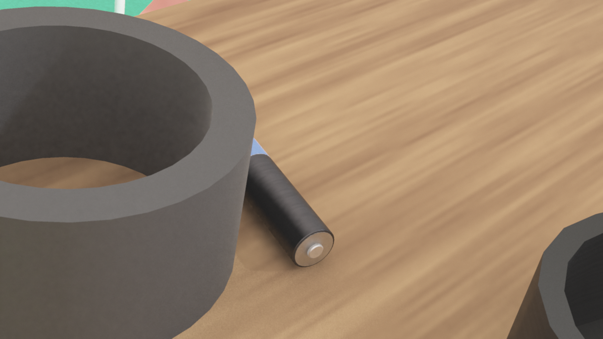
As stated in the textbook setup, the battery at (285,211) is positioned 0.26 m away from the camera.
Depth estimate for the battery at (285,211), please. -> 0.26 m.
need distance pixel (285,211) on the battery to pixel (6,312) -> 0.084 m.
